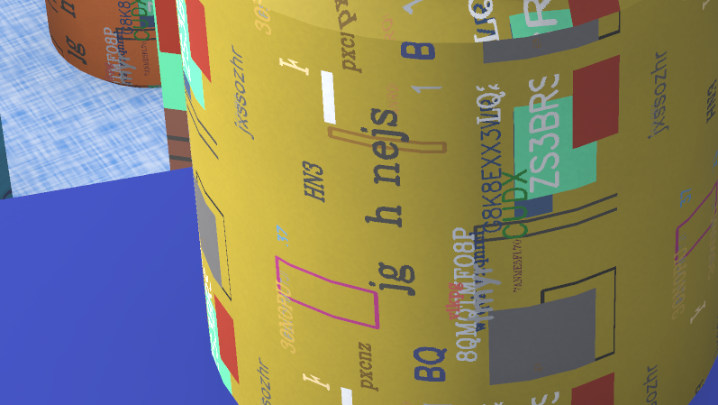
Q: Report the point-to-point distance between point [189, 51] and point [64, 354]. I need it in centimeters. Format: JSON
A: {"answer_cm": 8.2}
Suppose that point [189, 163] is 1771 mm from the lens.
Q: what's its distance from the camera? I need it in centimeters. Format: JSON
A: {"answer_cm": 177.1}
